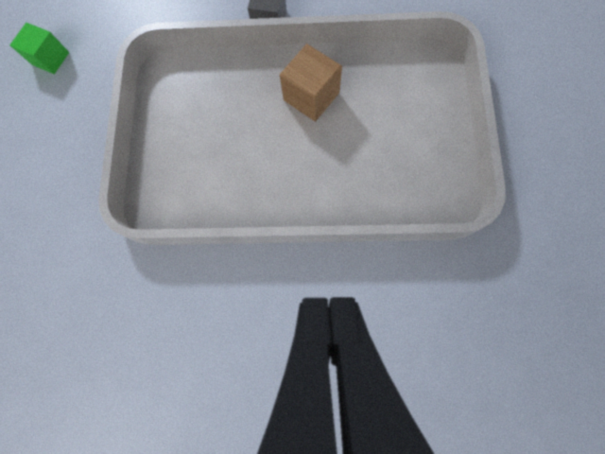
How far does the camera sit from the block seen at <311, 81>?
about 26 cm

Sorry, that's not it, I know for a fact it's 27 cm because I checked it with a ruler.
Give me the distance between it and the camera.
27 cm

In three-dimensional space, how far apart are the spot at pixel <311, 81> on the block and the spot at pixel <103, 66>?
about 20 cm

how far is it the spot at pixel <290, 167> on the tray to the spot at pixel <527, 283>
about 20 cm

